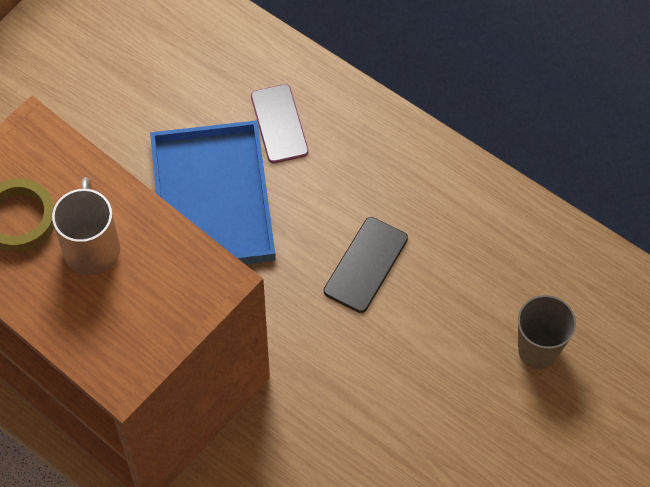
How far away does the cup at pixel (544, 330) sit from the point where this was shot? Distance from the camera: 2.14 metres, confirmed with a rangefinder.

2.14 metres

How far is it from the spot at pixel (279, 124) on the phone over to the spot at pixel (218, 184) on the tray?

0.13 metres

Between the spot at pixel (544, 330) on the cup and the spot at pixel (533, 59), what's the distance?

0.42 metres

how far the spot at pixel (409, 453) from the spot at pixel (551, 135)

0.62 metres

